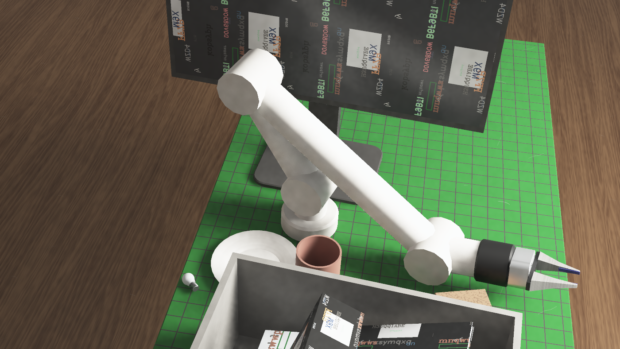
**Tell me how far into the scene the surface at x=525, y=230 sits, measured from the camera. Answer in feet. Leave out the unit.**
5

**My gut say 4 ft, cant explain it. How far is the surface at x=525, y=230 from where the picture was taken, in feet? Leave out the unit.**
5

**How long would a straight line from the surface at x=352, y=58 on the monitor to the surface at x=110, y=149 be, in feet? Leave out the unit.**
5

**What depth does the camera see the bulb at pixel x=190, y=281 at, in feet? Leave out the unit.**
4

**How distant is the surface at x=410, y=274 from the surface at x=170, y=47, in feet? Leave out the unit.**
2

